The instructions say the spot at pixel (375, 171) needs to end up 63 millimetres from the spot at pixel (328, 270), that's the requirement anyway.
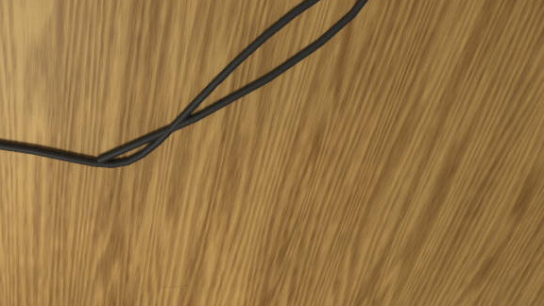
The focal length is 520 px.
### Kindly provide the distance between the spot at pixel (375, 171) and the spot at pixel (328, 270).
76 millimetres.

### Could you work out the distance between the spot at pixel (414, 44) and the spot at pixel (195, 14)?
111 millimetres.

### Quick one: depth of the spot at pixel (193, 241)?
301 millimetres.

